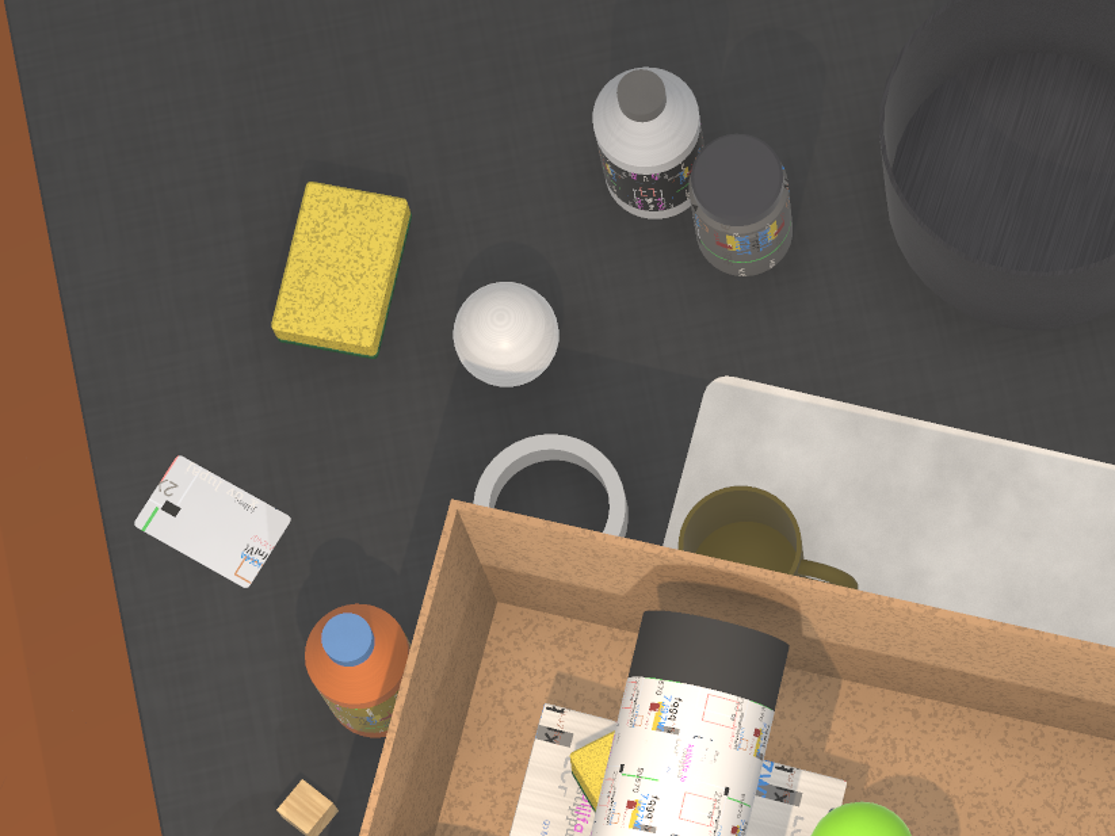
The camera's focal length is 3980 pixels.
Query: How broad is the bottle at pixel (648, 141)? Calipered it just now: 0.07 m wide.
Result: 0.07 m
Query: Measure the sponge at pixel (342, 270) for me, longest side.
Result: 0.11 m
